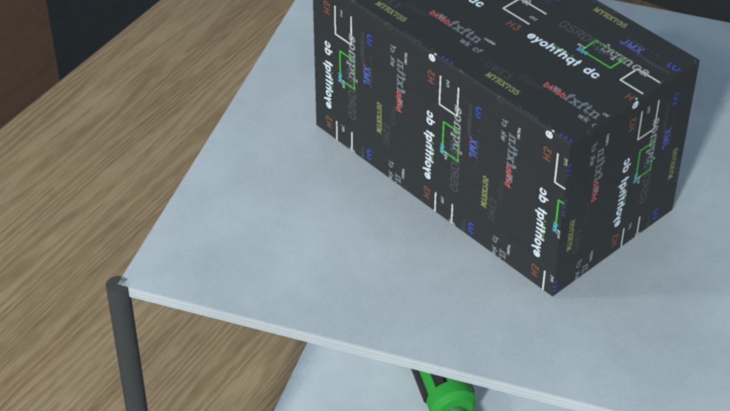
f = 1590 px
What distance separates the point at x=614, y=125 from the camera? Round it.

21 inches.

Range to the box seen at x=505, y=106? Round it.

21 inches.

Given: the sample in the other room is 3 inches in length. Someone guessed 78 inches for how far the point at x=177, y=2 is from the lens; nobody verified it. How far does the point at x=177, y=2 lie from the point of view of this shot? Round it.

42 inches.

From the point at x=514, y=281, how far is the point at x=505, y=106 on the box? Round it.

3 inches.

